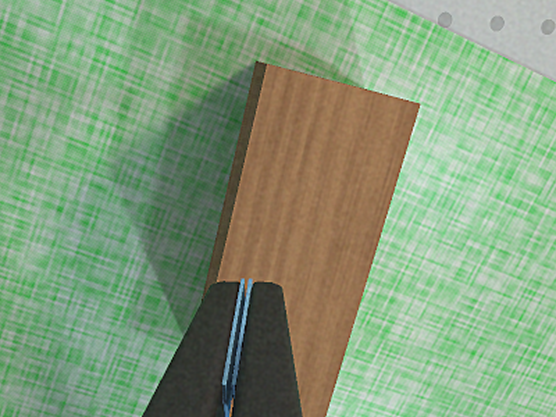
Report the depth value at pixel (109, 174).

I'd say 21 centimetres.

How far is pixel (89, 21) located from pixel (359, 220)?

Estimated: 11.8 centimetres.

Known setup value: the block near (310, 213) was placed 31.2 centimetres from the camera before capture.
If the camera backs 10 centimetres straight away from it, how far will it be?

That comes to 41.2 centimetres.

